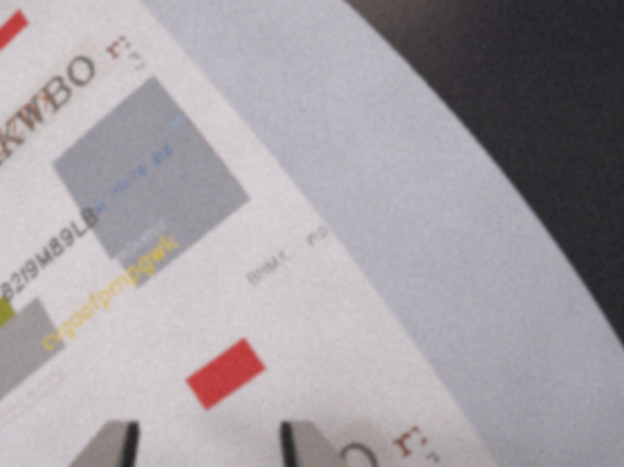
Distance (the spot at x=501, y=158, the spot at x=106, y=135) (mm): 105
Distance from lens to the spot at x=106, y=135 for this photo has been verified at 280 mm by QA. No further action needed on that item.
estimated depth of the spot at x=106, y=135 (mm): 280
